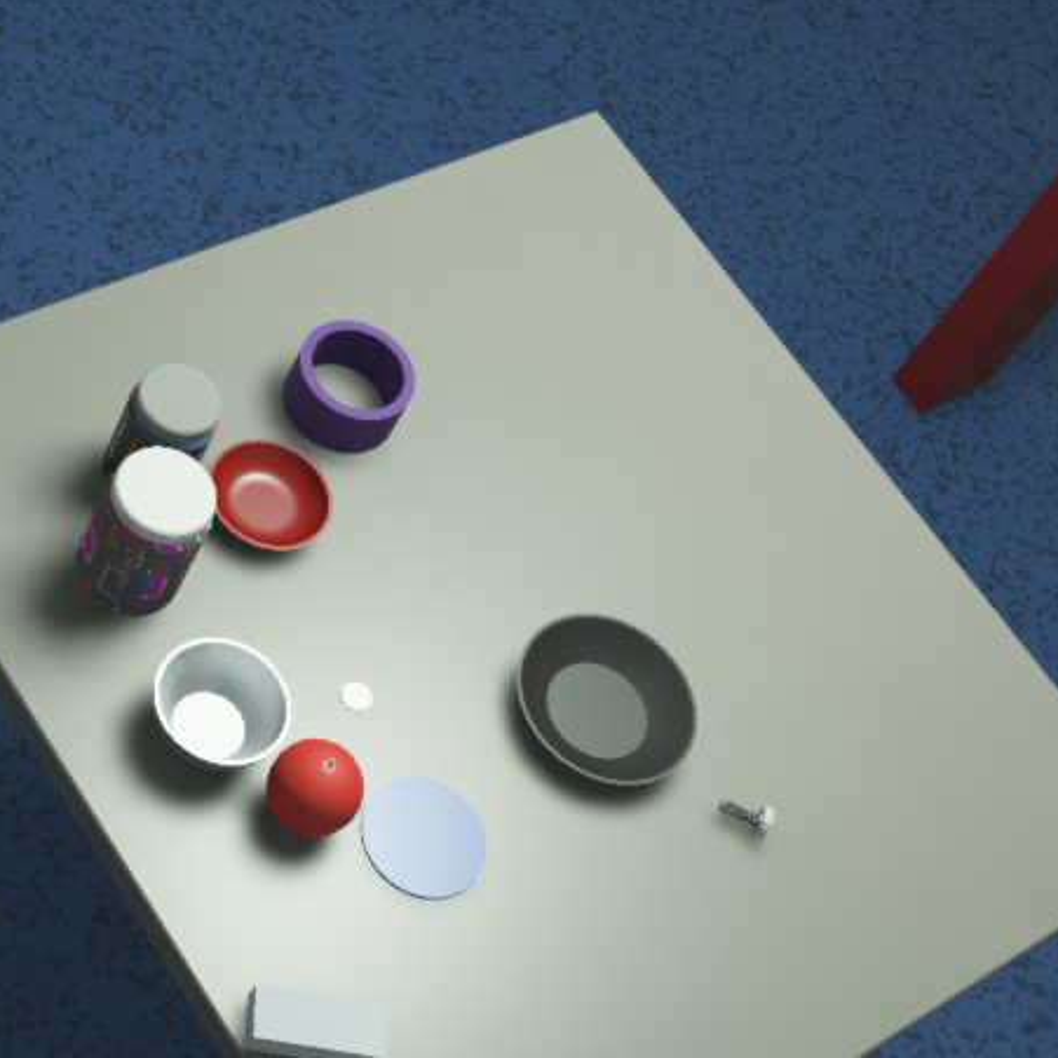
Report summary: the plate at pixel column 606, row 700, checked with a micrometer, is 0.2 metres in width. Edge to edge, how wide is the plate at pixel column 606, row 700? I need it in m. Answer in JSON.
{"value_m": 0.2}
